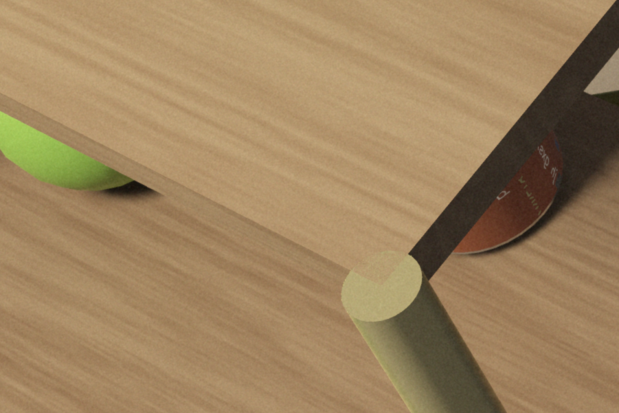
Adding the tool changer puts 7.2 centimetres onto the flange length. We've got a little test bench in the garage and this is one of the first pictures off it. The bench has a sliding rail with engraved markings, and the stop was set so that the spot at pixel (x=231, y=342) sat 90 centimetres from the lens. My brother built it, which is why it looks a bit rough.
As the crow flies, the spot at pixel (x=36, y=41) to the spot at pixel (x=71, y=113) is 2 centimetres.
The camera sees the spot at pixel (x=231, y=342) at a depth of 90 centimetres.
